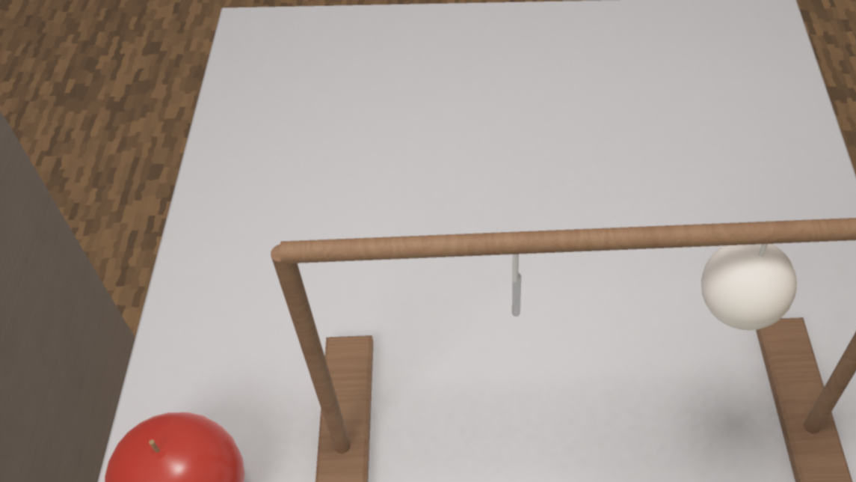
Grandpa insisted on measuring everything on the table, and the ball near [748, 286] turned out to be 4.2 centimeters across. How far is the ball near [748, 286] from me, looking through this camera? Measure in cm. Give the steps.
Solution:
Physical size = 4.2 cm, as given
Edge pixels: (701, 287), (796, 287)
Size in the image = 796 - 701 = 95 px
Focal length: about 910 px
Distance from the camera = focal length * physical size / size in the image = 910 * 4.2 / 95 = 40.2 cm
